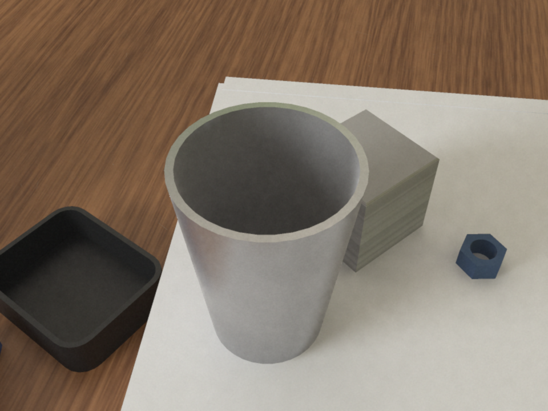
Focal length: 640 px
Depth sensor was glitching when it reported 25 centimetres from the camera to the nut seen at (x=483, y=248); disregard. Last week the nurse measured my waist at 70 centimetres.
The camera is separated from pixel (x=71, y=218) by 82 centimetres.
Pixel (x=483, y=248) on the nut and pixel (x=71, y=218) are 62 centimetres apart.
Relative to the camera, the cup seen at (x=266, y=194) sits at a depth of 27 centimetres.
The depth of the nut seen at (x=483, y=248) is 31 centimetres.
